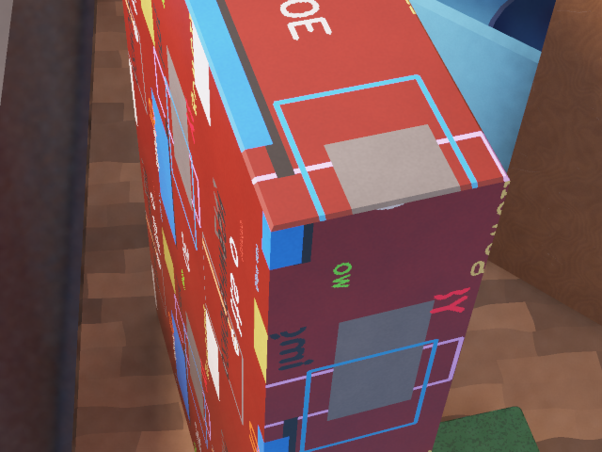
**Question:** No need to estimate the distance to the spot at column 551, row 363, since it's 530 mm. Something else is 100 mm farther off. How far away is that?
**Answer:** 630 mm

